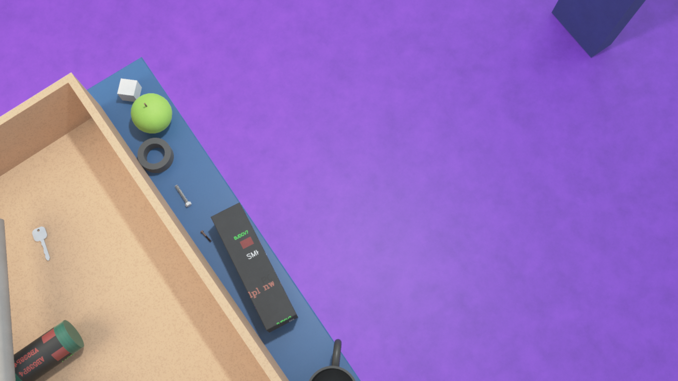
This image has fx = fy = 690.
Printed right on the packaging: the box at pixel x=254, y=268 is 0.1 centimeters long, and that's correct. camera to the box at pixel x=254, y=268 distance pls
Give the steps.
0.1 centimeters can't be right, so I'll go by the picture.
Actual span ≈ 18.4 cm
Edges: (224, 209), (282, 325)
Span in pixels = sqrt((282 - 224)^2 + (325 - 209)^2) = 130 px
Distance from the camera = focal length * actual span / span in pixels = 690 * 18.4 / 130 = 97.7 cm
